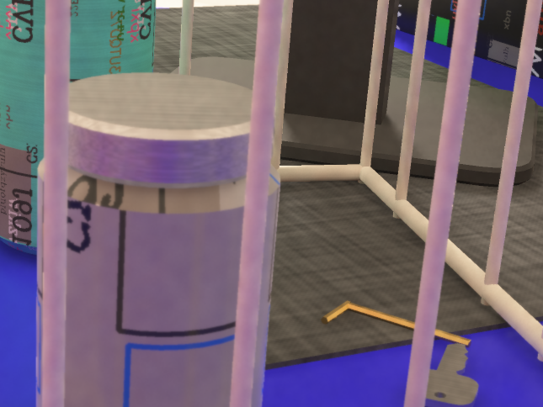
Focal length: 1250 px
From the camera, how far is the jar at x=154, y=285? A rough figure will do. 12 inches
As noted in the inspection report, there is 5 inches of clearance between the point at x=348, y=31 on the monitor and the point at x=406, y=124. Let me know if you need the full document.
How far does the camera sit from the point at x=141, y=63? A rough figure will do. 19 inches
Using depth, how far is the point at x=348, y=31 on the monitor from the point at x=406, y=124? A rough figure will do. 5 inches
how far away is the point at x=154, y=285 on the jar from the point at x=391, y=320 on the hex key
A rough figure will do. 7 inches
